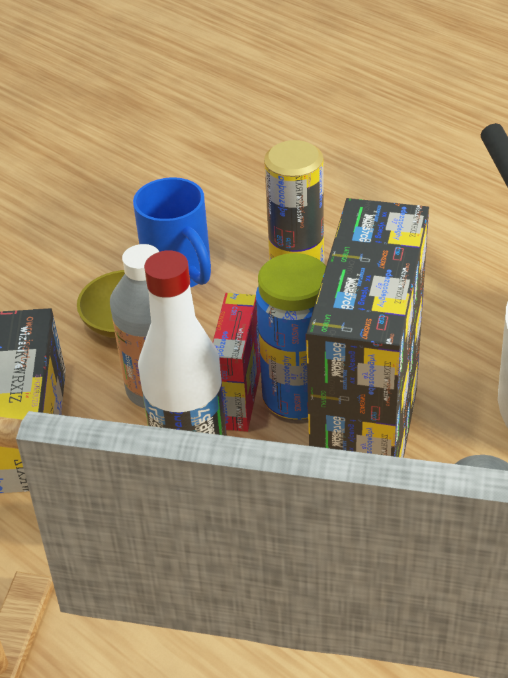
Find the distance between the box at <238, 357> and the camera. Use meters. Approx. 0.939 meters.
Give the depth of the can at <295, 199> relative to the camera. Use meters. Approx. 1.059 meters.
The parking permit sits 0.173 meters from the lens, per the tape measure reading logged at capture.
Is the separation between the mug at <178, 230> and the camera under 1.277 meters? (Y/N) Y.
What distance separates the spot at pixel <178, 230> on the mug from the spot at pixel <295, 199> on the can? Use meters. Approx. 0.113 meters.
